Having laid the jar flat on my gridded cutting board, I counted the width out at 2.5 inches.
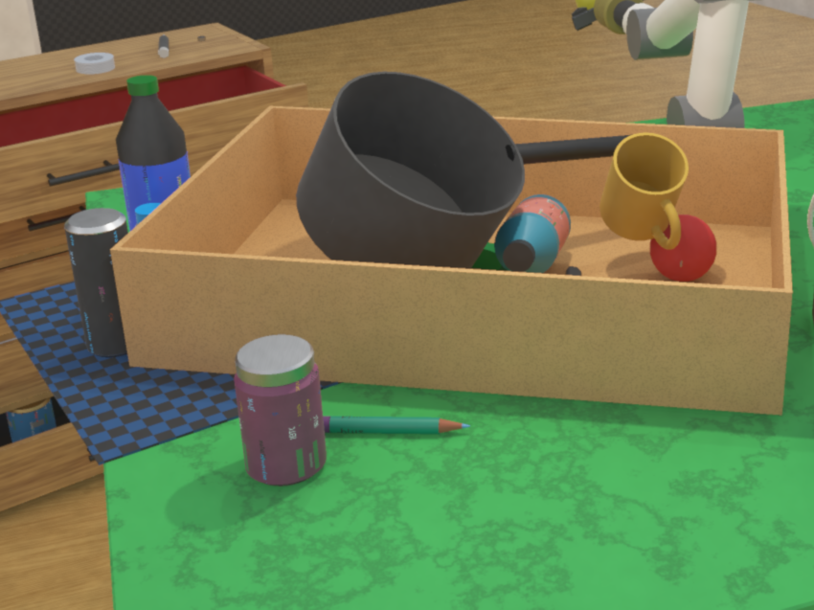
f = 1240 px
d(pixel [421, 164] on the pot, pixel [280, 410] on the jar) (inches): 17.3
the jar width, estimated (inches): 2.5
